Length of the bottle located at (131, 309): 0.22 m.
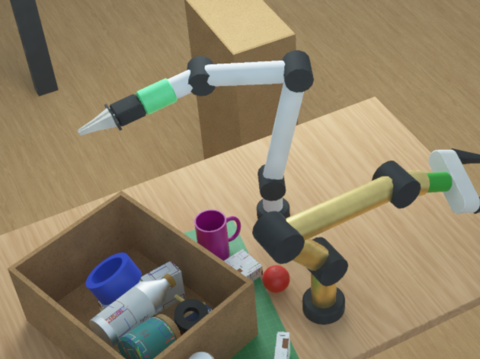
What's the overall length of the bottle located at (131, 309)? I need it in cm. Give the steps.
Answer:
Actual size = 22.0 cm (your figure)
There's nothing to calculate: the length is 22.0 cm.
